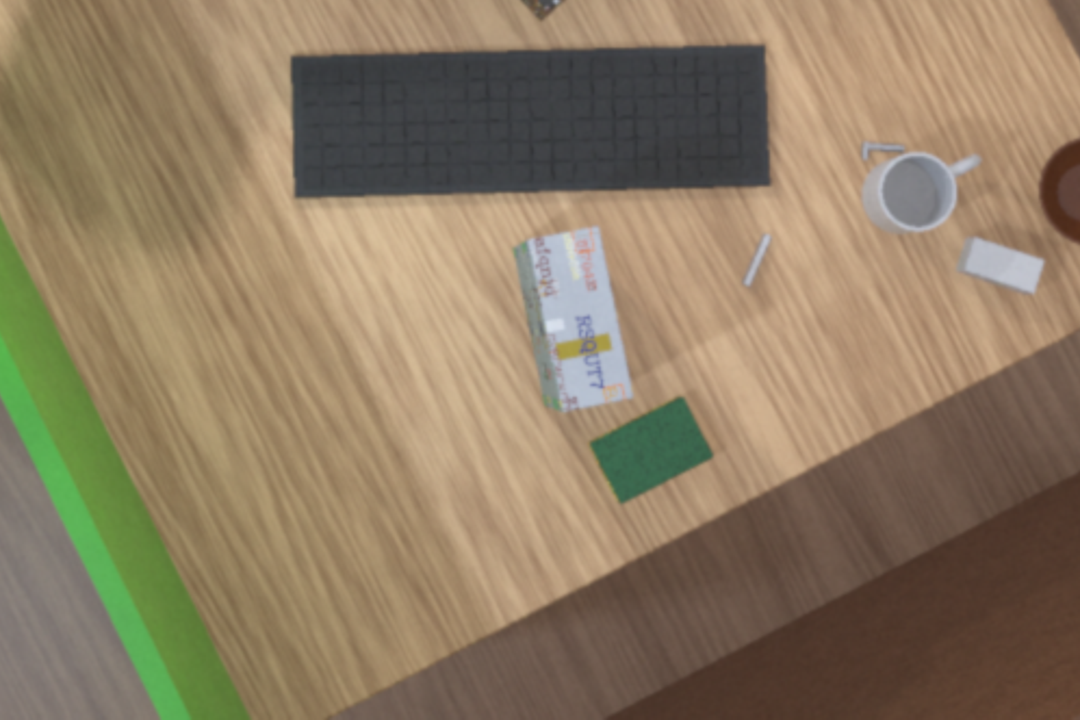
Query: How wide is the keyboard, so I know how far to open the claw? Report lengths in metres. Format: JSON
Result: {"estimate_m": 0.13}
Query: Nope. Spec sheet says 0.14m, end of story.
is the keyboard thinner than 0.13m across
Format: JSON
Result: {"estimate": false}
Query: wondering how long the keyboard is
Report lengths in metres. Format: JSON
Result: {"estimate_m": 0.46}
